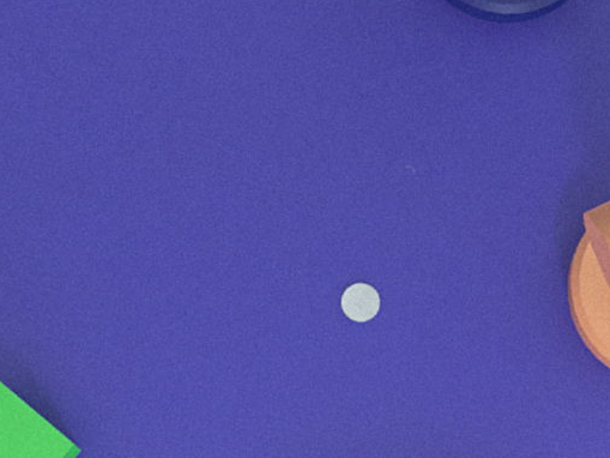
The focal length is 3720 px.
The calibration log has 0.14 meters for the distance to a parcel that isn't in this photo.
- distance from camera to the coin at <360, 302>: 1.9 meters
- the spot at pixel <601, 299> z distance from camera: 1.87 meters
